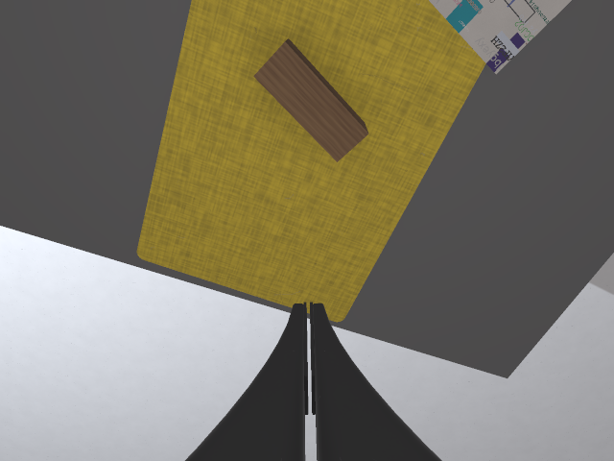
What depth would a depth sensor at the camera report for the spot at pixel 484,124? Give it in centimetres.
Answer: 35.9 centimetres or so.
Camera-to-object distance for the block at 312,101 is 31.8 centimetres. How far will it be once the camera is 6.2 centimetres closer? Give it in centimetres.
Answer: That would be 25.6 centimetres.
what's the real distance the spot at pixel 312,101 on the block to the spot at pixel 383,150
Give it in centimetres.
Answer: 8.9 centimetres
